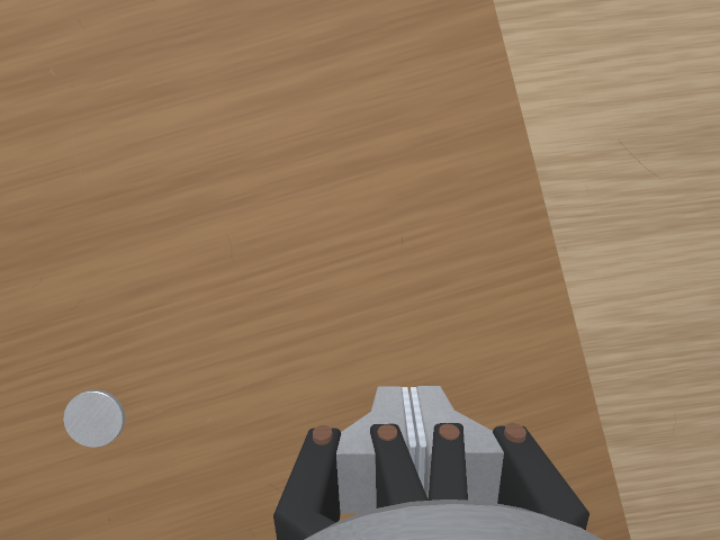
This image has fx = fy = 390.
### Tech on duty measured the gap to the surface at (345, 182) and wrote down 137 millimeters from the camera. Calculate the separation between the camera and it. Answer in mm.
In camera coordinates, the surface at (345, 182) has a depth of 137 millimeters.

